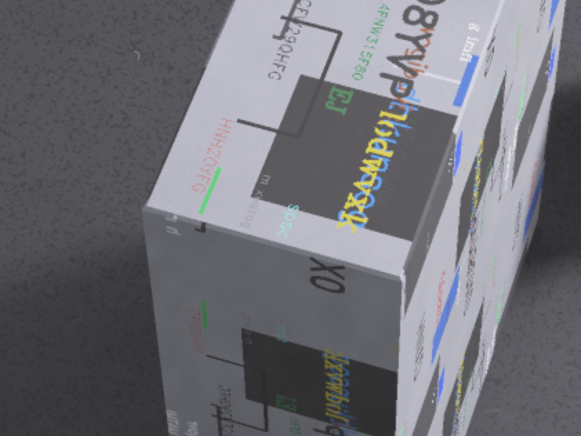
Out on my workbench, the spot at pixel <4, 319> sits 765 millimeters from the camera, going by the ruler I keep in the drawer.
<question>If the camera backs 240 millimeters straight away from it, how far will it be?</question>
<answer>1005 millimeters.</answer>
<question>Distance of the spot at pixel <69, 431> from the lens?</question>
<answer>744 millimeters.</answer>
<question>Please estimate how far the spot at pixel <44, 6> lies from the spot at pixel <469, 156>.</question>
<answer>288 millimeters.</answer>
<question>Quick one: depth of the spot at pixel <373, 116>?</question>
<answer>542 millimeters.</answer>
